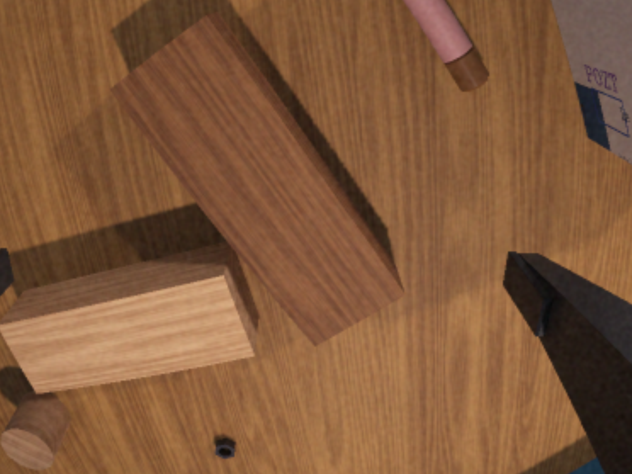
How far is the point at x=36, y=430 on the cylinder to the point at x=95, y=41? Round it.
About 17 centimetres.
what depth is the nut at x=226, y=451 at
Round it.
Maybe 27 centimetres.
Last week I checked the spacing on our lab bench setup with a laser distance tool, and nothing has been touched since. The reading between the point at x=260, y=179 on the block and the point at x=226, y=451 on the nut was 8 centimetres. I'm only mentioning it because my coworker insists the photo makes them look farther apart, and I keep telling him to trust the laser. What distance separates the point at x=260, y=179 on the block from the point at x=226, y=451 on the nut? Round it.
I get 8 centimetres.
